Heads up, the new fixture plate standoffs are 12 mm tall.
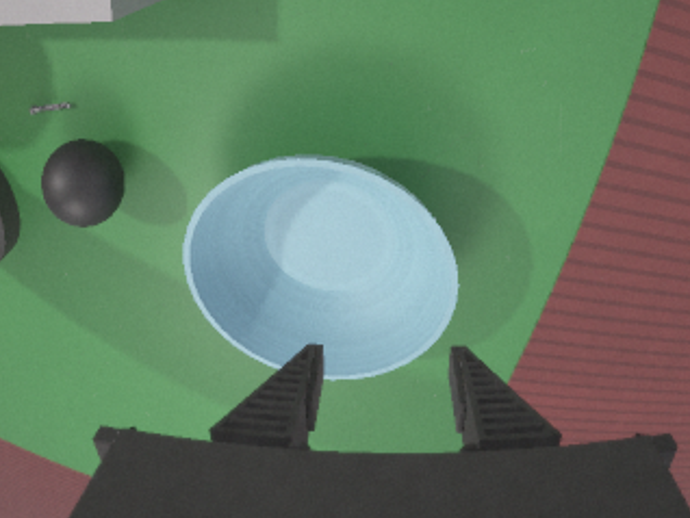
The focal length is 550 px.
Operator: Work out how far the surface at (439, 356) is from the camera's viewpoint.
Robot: ~313 mm
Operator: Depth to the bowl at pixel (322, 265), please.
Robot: ~279 mm
